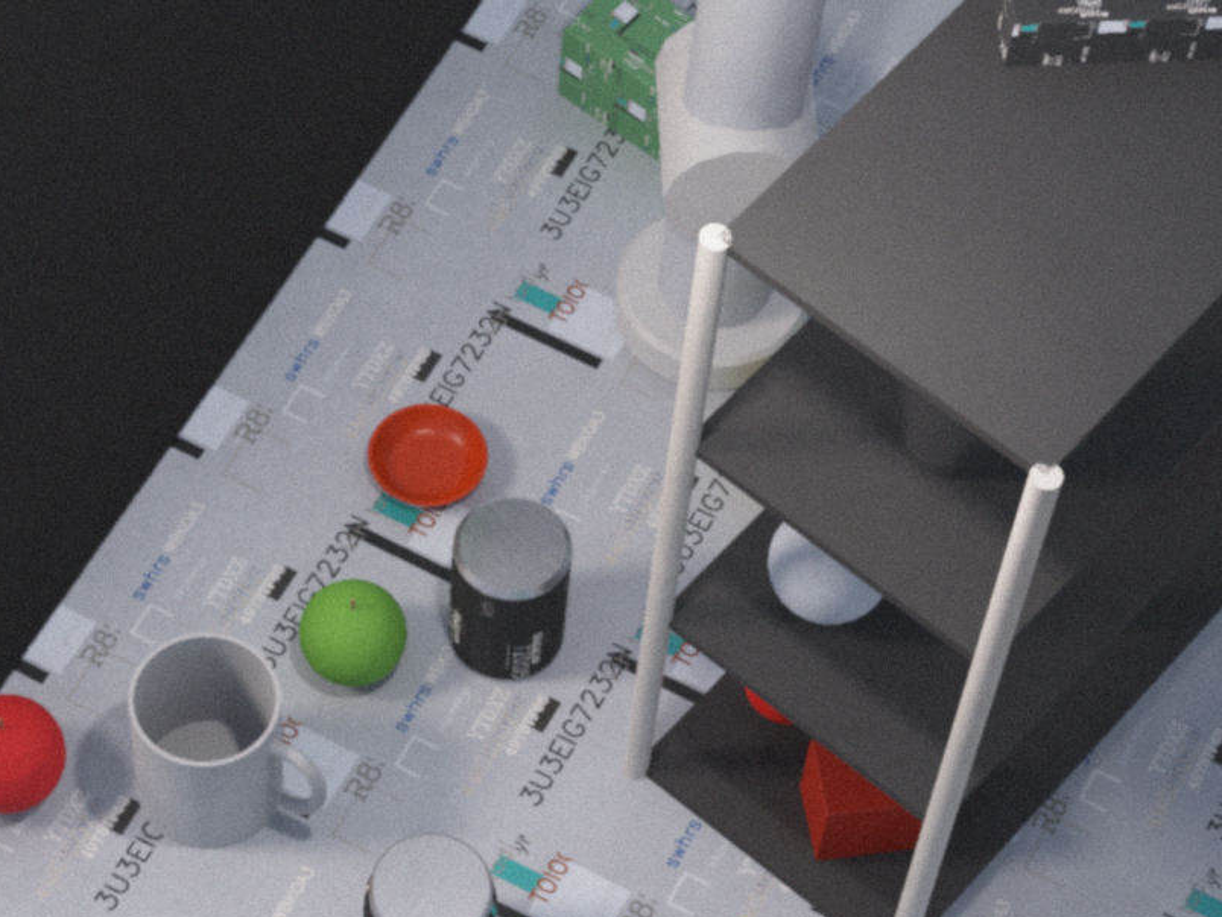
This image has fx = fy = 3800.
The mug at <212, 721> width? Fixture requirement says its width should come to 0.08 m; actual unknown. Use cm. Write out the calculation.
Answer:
Depth ≈ 231.7 cm
Edge pixels: (135, 770), (280, 710)
Apparent span = √((280 - 135)² + (770 - 710)²) = 157 px
Actual span = depth · apparent span / focal length = 231.7 · 157 / 3800 = 9.6 cm
